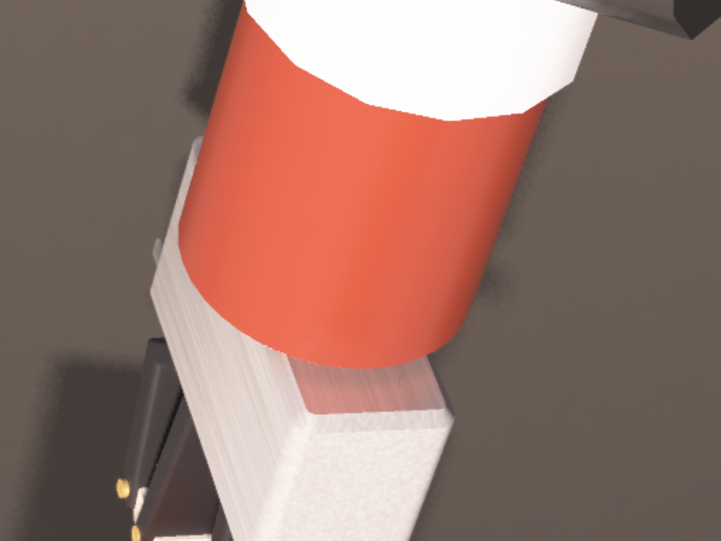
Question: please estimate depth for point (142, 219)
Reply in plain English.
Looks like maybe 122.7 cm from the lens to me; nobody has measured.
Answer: Approximately 105 cm.

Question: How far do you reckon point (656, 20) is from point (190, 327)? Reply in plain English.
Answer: About 18 cm apart.

